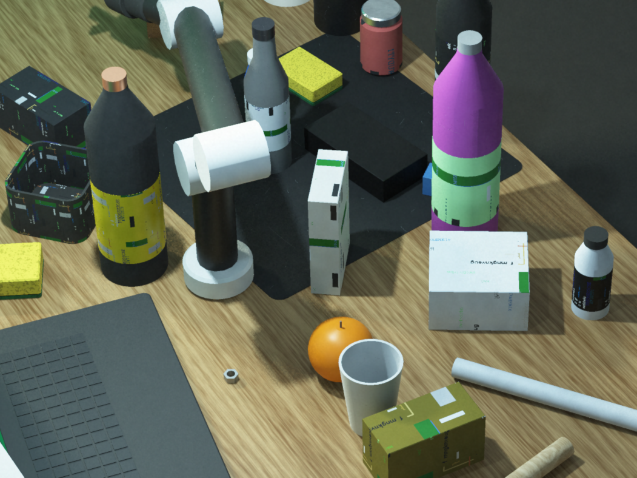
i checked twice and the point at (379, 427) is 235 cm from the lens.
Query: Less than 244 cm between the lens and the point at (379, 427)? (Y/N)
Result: Y
